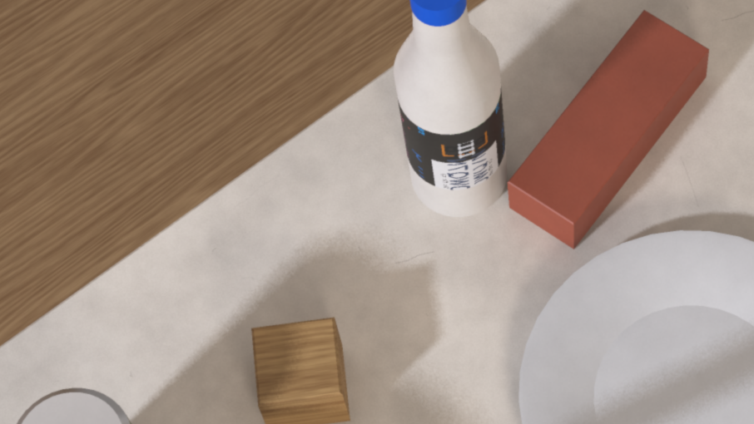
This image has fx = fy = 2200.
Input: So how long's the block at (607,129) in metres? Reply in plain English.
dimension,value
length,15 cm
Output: It's 0.15 m long.
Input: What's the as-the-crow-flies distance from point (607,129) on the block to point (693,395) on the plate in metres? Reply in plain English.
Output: Straight line: 0.17 m.
